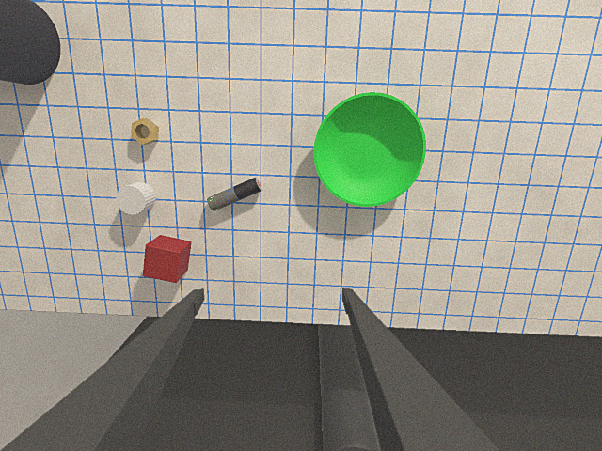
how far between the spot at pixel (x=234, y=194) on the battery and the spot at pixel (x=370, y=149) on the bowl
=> 16.8 centimetres.
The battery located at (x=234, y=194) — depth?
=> 39.4 centimetres.
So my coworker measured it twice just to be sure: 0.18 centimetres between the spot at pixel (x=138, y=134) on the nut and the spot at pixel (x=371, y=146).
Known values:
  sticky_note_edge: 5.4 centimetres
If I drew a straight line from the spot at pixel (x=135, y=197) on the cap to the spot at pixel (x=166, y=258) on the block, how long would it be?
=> 8 centimetres.
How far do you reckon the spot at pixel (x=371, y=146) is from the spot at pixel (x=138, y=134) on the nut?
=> 0.18 centimetres can't be right. It looks like about 27.2 centimetres.
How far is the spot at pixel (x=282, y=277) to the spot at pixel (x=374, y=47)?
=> 29.5 centimetres.
